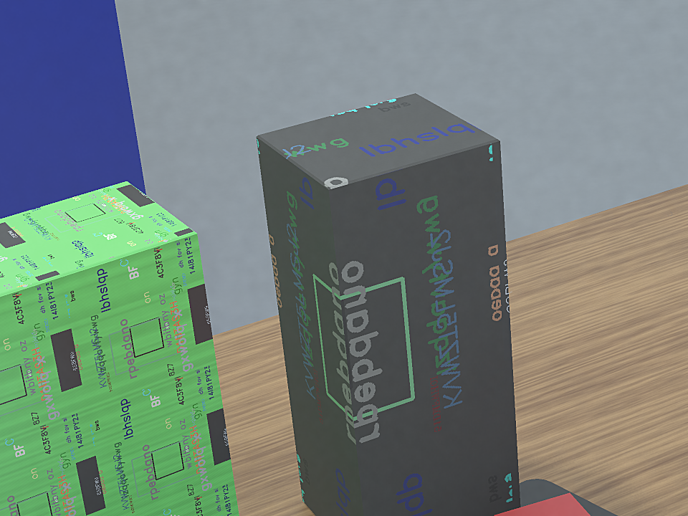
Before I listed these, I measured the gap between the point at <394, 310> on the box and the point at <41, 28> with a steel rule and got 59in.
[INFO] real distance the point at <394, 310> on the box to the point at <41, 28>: 59in
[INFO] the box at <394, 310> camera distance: 25in
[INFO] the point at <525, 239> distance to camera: 38in
